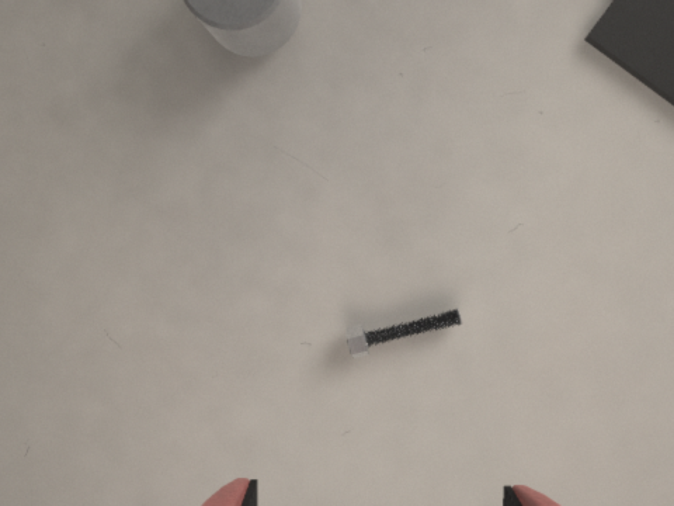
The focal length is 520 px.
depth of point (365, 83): 17.2 centimeters
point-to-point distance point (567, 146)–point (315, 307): 10 centimeters
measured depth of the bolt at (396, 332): 17.1 centimeters
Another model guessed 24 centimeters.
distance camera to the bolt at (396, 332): 17.1 centimeters
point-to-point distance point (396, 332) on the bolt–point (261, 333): 4.7 centimeters
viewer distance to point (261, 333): 18.1 centimeters
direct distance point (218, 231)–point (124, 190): 3.6 centimeters
